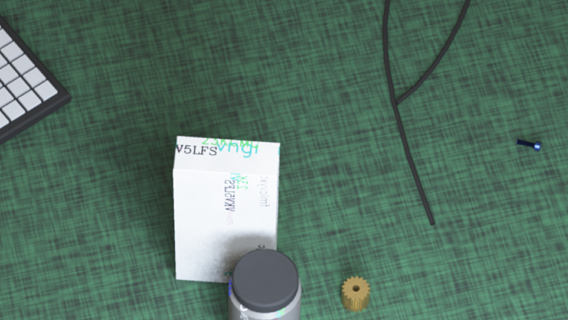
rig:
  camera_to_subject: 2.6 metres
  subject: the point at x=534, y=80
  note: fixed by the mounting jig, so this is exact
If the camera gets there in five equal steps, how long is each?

0.52 metres

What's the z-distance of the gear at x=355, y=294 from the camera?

~2.46 metres

